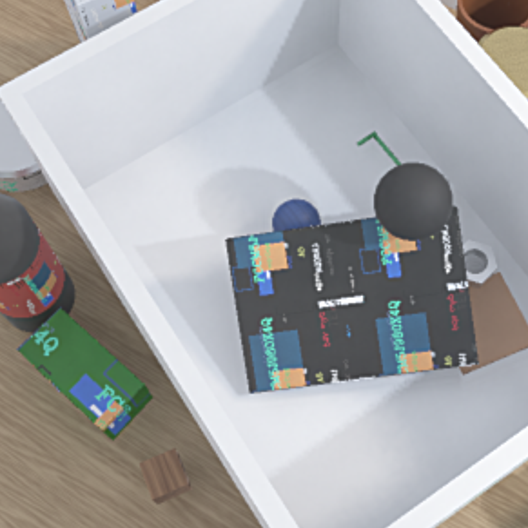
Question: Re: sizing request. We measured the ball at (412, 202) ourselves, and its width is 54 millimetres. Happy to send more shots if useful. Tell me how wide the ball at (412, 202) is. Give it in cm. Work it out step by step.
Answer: Physical span ≈ 5.4 cm (given)
So the width is 5.4 cm.
